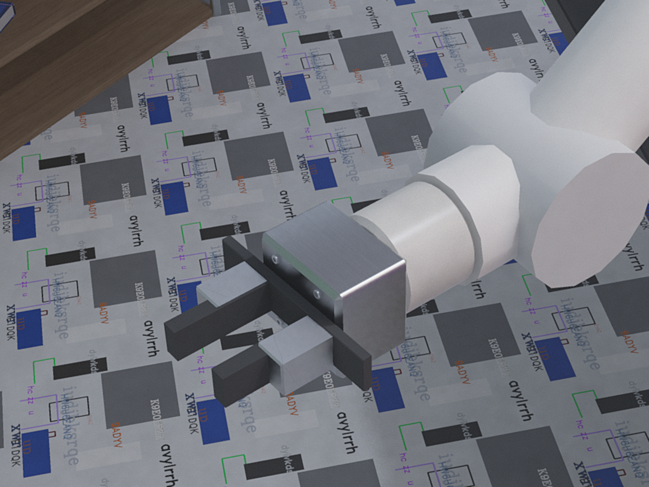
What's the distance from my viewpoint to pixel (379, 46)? about 2622 mm
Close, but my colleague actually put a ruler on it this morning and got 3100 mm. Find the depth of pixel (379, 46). 3100 mm
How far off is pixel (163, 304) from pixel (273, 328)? about 206 mm
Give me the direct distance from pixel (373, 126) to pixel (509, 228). about 1995 mm
